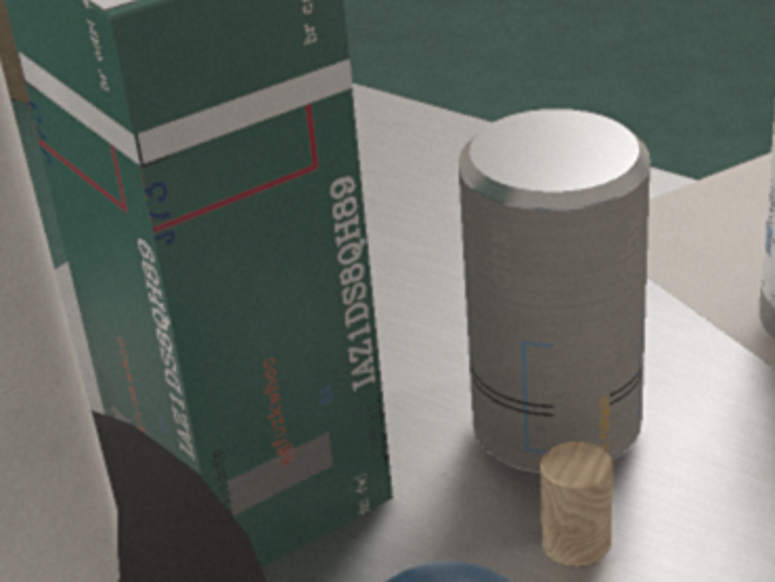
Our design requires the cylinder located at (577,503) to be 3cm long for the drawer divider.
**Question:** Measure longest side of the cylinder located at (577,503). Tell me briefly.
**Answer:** Roughly 4cm at its longest.

